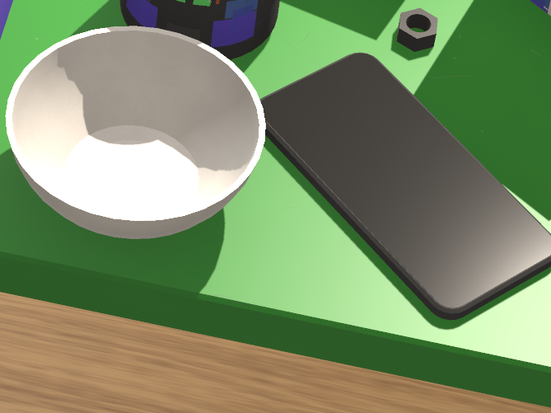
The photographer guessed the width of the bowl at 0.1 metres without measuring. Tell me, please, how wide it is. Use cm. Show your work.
Distance ~ 120.9 cm
Edges: (7, 132), (264, 132)
Size in the image = 264 - 7 = 257 px
Focal length ~ 2600 px
Actual size = distance * size in the image / focal length = 120.9 * 257 / 2600 = 12.0 cm
